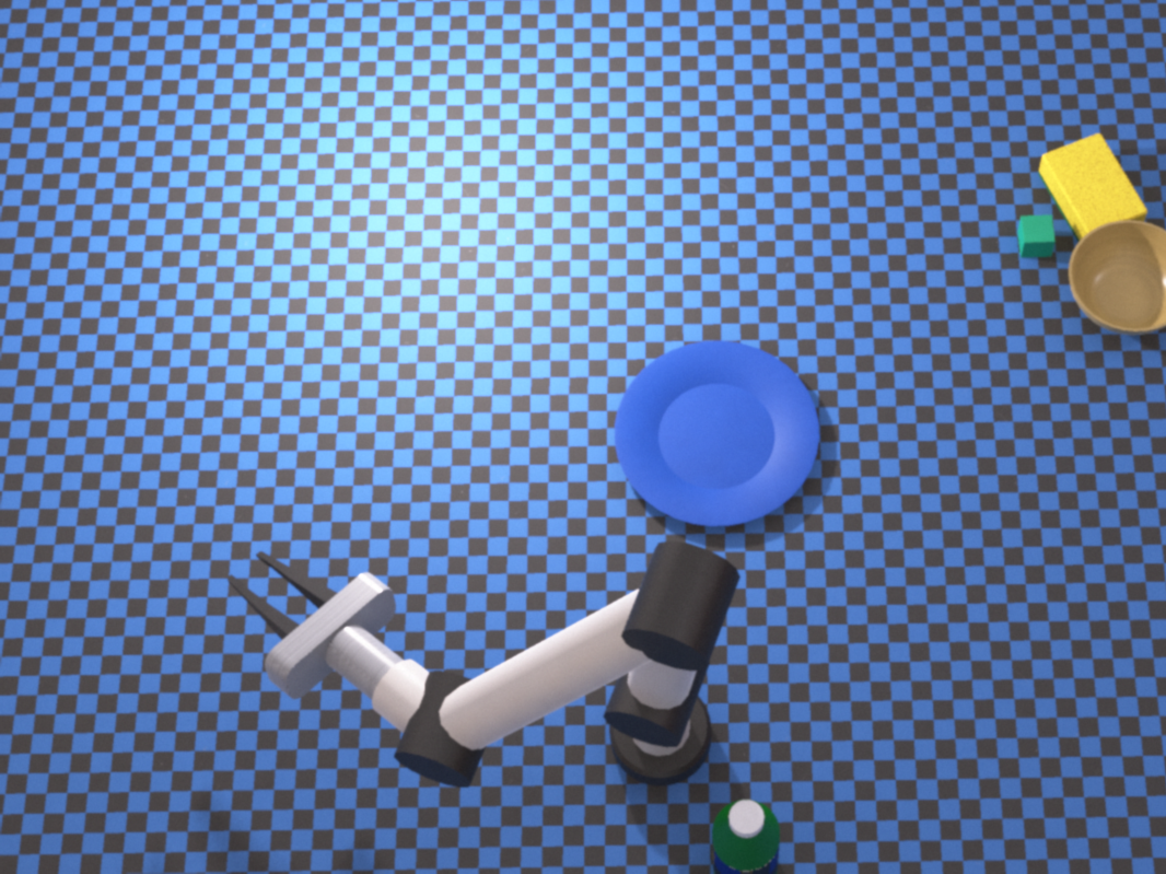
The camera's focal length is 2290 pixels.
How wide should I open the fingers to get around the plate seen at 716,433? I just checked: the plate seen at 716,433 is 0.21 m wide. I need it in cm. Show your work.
Real size ≈ 21.0 cm (from the question)
There's nothing to calculate: the width is 21.0 cm.
